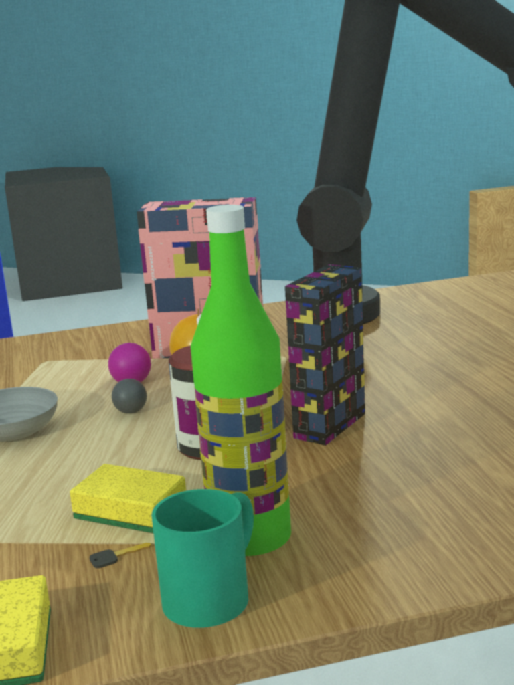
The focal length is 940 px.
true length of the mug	10.8 cm
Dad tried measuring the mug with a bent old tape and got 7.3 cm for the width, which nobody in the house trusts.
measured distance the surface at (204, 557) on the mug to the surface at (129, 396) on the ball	43.1 cm
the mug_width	6.9 cm
